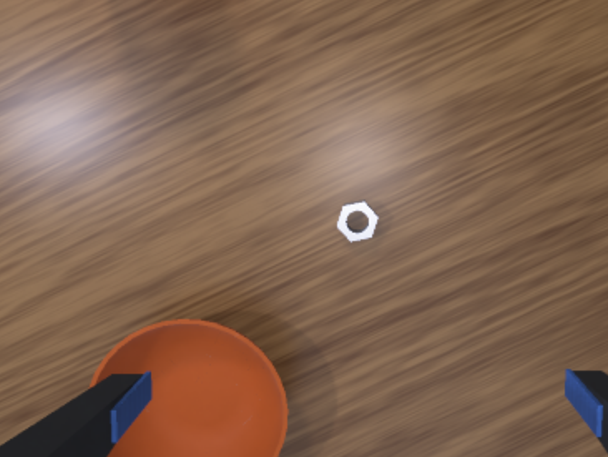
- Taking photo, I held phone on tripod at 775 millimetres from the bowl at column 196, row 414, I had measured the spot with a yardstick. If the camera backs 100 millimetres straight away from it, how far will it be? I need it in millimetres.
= 875
